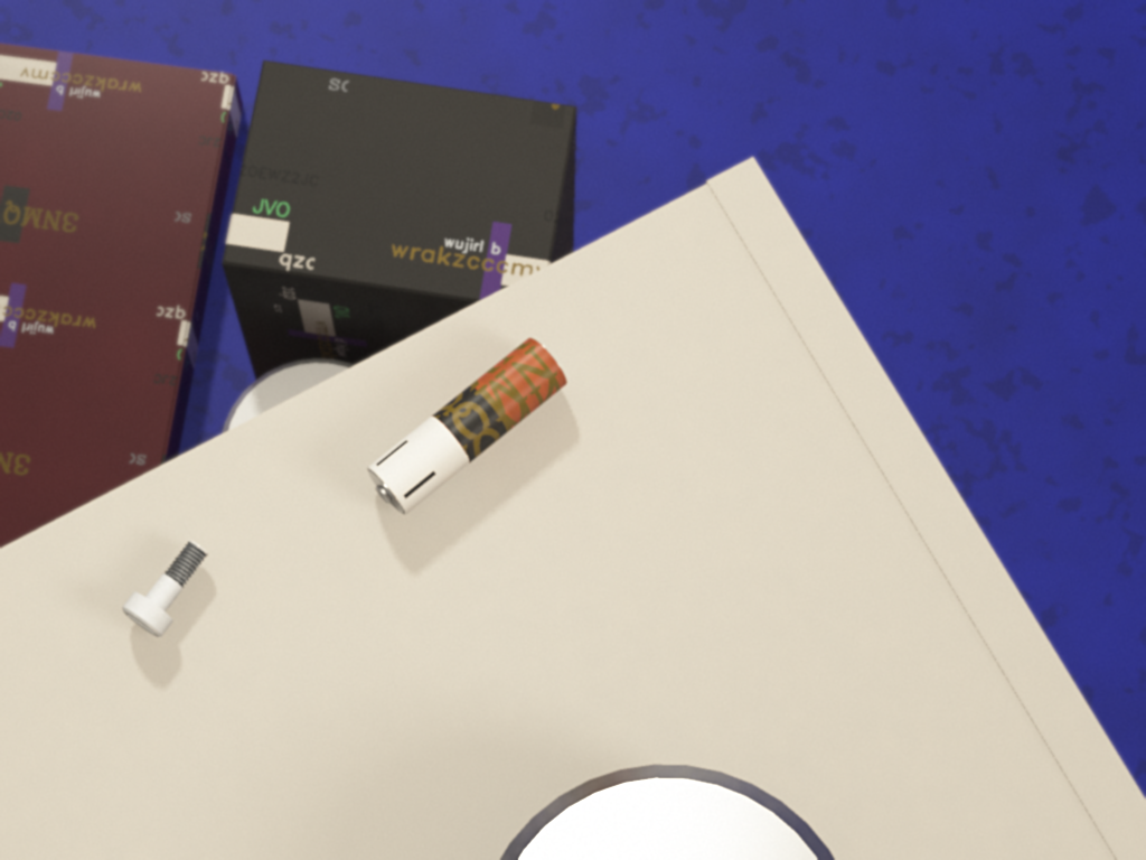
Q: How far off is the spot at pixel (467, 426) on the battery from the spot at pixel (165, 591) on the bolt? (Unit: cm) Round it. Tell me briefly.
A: 8 centimetres
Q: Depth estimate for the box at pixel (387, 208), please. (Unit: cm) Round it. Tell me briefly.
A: 89 centimetres from the camera.
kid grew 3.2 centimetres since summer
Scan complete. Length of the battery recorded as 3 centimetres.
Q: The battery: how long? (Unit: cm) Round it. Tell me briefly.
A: It's 3 centimetres long.
